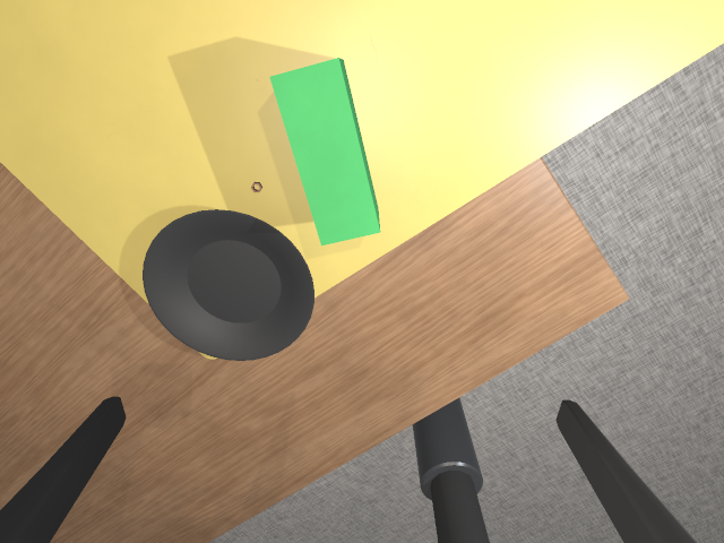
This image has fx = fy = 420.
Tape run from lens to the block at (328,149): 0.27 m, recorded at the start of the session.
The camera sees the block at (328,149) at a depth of 0.27 m.
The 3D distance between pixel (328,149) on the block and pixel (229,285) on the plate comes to 0.17 m.
